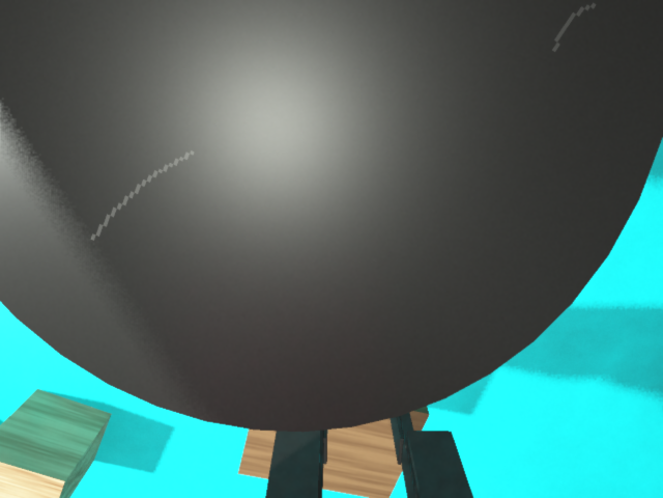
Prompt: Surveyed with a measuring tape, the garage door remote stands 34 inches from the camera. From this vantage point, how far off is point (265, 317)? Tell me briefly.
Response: 0.7 inches, roughly.

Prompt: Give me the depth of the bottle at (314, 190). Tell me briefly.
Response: About 0.6 inches.

